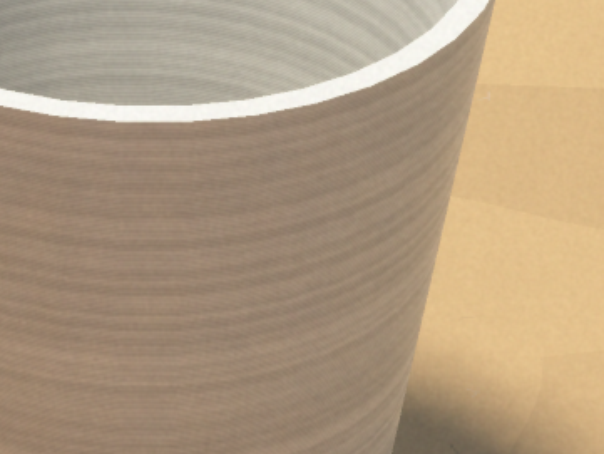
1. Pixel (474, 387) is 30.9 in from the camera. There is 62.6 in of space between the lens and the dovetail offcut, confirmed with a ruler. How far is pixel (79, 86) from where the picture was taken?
around 29.4 in
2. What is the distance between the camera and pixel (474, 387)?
30.9 in
